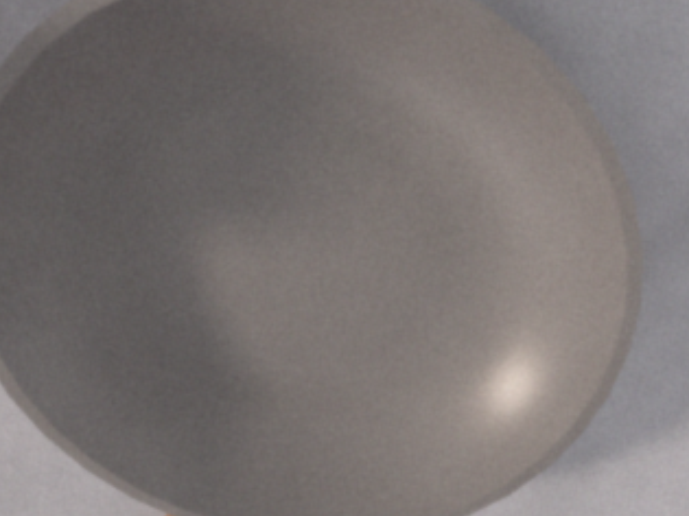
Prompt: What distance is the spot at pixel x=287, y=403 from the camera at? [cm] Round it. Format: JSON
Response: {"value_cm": 20}

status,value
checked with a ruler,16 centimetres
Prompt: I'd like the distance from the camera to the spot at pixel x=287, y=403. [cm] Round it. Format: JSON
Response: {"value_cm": 16}

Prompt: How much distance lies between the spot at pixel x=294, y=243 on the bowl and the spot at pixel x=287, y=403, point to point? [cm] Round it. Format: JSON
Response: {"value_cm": 3}

